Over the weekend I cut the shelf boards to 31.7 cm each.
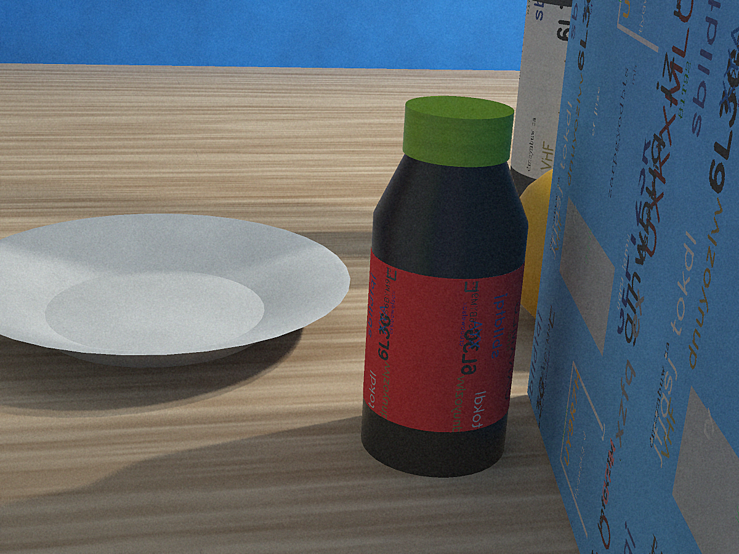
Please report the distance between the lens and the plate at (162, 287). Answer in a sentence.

The z-distance from the camera to the plate at (162, 287) is 42.9 cm.

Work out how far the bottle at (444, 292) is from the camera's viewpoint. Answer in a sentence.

Relative to the camera, the bottle at (444, 292) sits at a depth of 29.2 cm.

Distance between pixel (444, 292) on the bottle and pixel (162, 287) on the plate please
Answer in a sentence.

As the crow flies, pixel (444, 292) on the bottle to pixel (162, 287) on the plate is 17.1 cm.

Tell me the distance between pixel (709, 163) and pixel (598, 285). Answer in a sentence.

The 3D distance between pixel (709, 163) and pixel (598, 285) comes to 8.2 cm.

